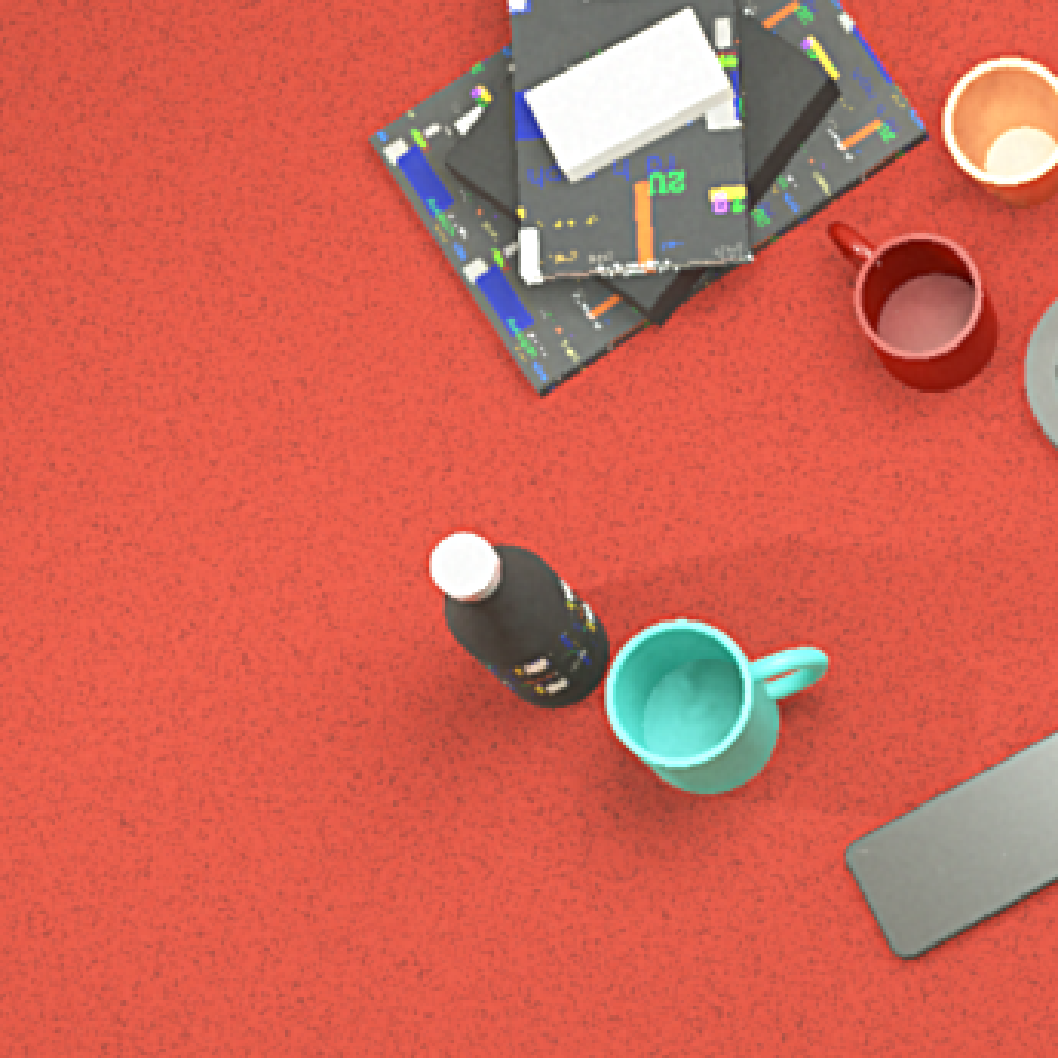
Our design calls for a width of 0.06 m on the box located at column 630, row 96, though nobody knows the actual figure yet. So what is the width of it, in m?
0.05 m

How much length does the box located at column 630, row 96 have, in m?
0.1 m

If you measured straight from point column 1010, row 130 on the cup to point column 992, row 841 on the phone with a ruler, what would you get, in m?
0.38 m

